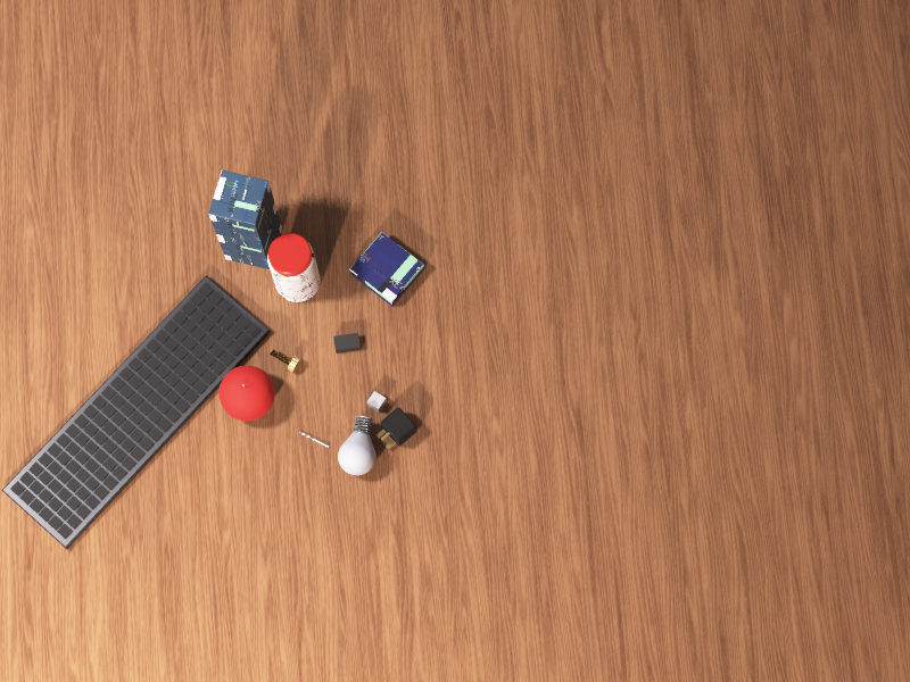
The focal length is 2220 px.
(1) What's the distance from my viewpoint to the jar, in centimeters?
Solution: 318 cm
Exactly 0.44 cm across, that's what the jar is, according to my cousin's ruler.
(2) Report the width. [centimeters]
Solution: It looks closer to 6 cm, so I'd double-check that 0.44 cm.
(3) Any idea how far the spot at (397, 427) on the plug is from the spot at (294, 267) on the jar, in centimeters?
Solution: 28 cm
